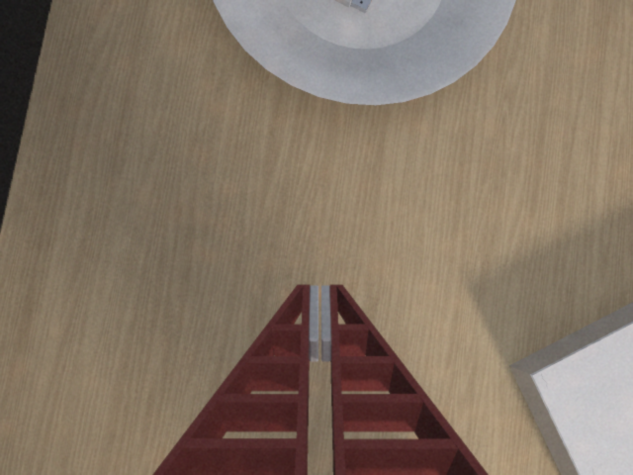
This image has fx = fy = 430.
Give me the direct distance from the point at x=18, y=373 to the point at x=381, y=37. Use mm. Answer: around 336 mm
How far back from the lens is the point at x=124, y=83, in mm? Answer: around 297 mm
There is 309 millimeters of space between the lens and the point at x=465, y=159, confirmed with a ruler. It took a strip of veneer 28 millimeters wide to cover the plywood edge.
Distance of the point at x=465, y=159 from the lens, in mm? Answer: 309 mm
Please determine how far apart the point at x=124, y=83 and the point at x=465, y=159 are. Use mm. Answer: around 247 mm
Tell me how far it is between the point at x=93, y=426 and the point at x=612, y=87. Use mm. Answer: around 439 mm
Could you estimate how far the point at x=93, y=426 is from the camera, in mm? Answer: around 277 mm
